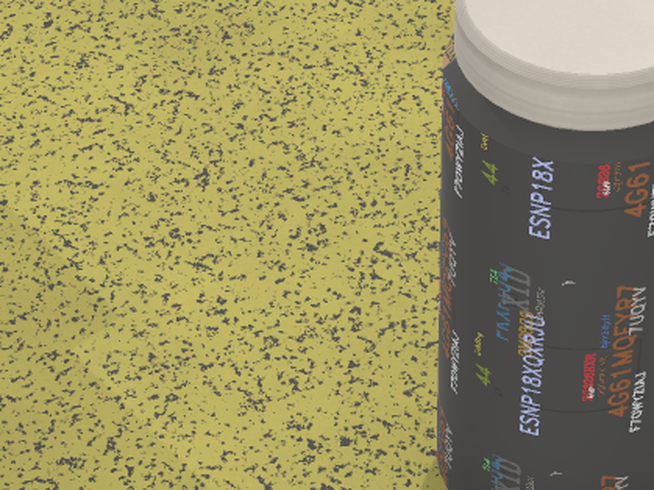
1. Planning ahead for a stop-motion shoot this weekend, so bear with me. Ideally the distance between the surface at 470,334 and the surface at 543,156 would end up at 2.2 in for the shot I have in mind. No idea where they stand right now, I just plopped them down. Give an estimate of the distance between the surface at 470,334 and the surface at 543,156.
2.5 in.
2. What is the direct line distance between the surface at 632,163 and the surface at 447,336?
3.2 in.
